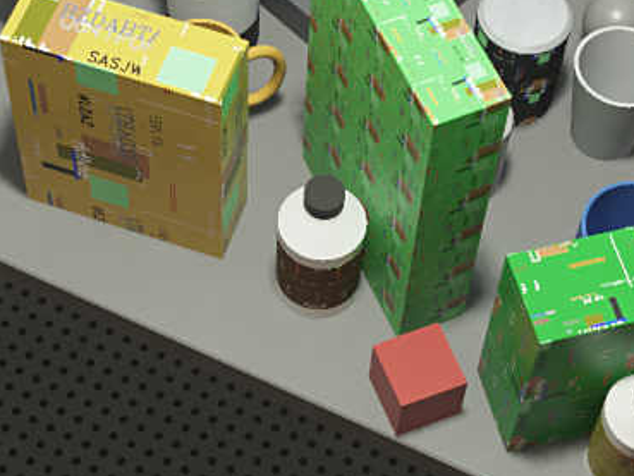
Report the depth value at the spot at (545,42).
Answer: ~138.3 cm.
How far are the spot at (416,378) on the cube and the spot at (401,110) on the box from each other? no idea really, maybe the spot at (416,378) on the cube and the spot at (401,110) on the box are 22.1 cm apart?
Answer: ~22.5 cm.
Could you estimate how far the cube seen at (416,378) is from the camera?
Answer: ~129.7 cm.
